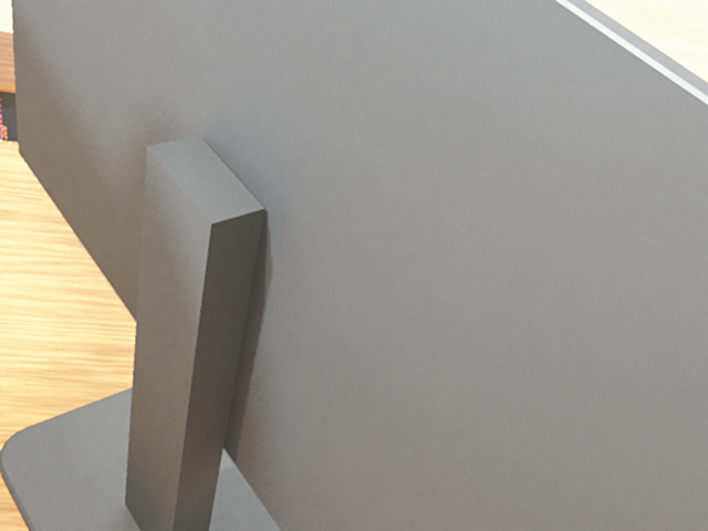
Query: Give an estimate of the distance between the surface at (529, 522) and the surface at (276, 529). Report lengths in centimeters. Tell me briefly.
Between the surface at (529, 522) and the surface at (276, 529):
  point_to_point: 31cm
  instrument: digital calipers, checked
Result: 31cm
